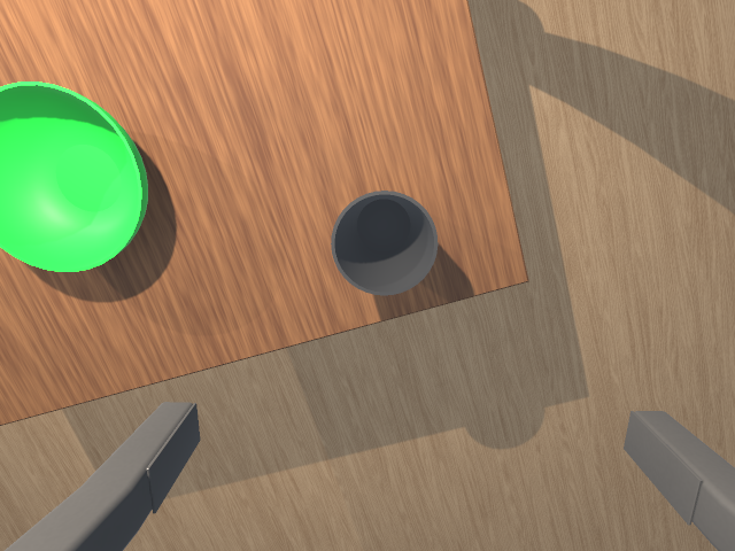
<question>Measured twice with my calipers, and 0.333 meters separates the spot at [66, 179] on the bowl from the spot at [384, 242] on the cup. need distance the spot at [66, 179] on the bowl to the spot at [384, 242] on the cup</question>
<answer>0.333 meters</answer>
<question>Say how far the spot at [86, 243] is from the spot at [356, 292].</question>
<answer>0.282 meters</answer>
